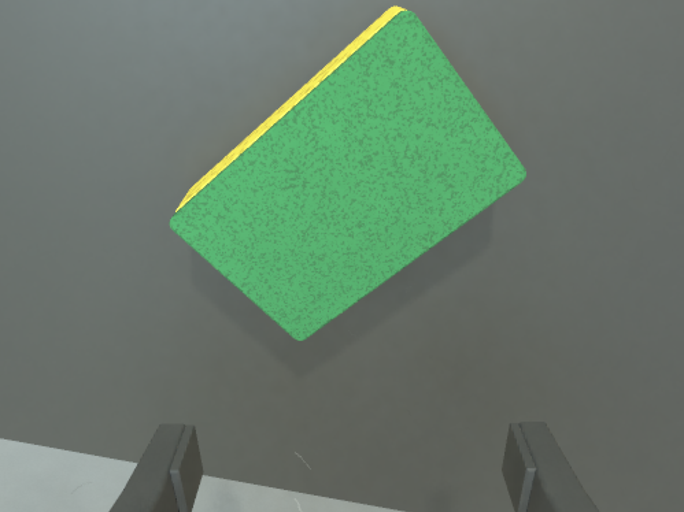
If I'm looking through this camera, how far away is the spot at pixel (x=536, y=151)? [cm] 19
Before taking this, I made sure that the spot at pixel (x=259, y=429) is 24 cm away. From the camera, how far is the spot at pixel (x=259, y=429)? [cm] 24
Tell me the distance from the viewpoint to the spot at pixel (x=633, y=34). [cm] 17
